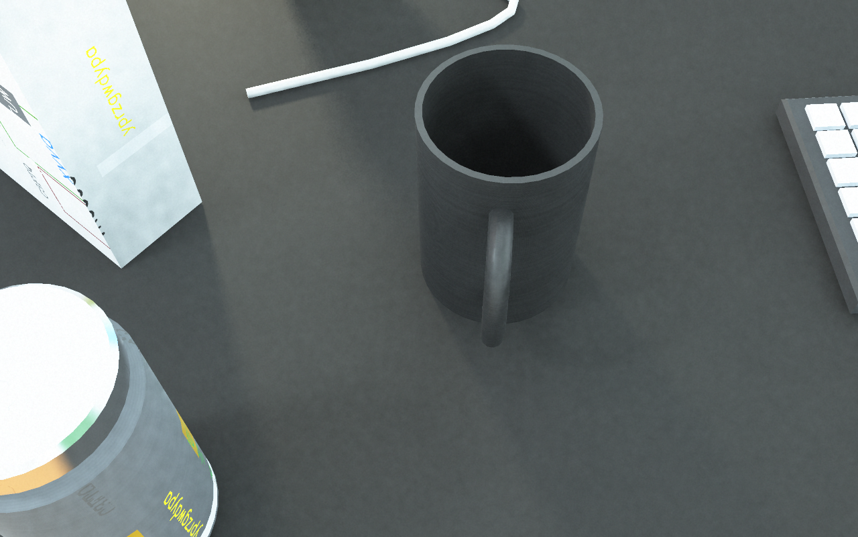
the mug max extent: 128 millimeters
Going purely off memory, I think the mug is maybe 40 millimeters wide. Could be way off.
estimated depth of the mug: 411 millimeters
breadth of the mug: 71 millimeters
